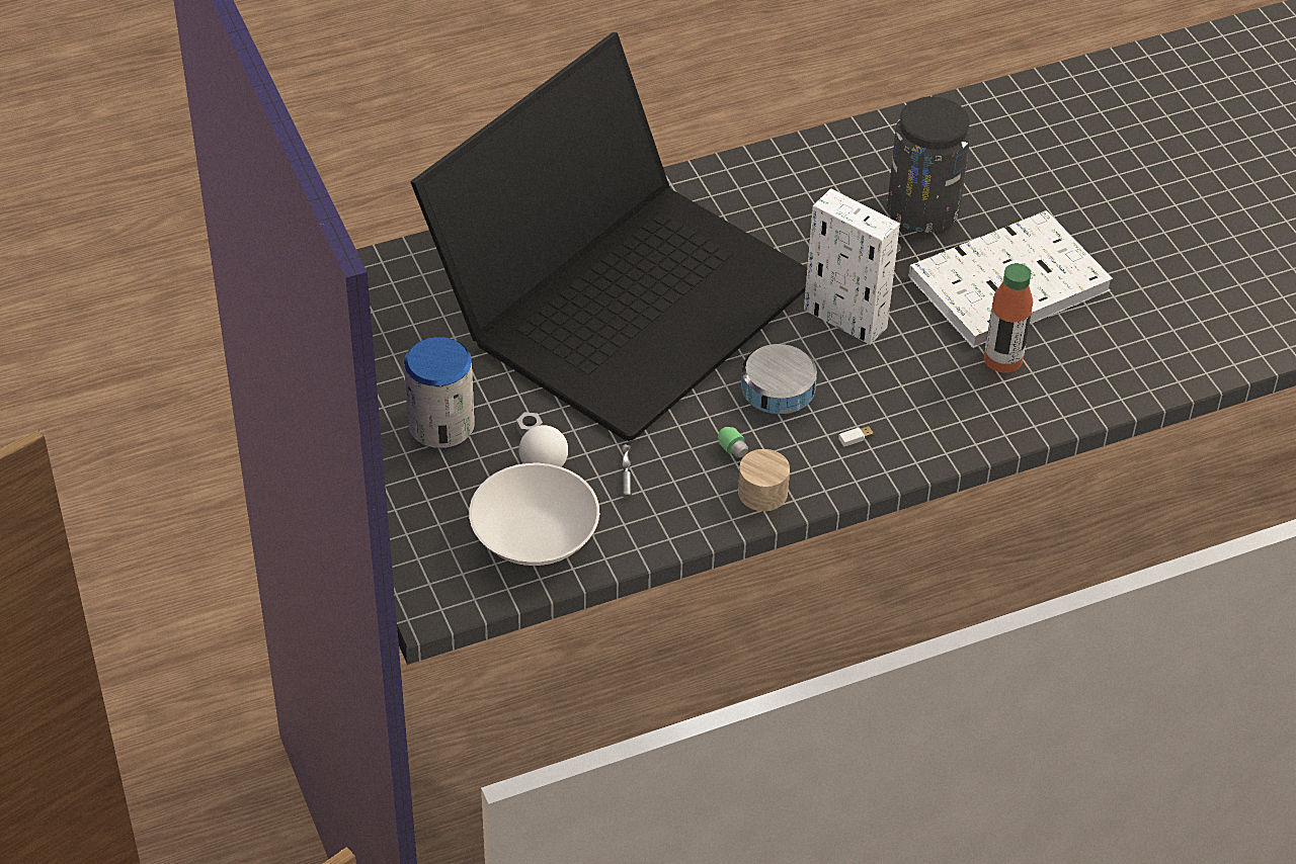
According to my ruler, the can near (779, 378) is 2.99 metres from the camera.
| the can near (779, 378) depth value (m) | 2.99 |
